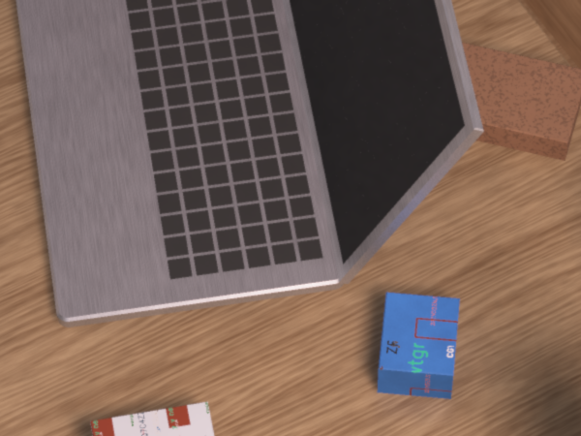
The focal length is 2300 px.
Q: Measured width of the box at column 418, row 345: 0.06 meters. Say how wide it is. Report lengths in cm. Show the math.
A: Physical size = 6.0 cm (your figure)
Answer: 6.0 cm
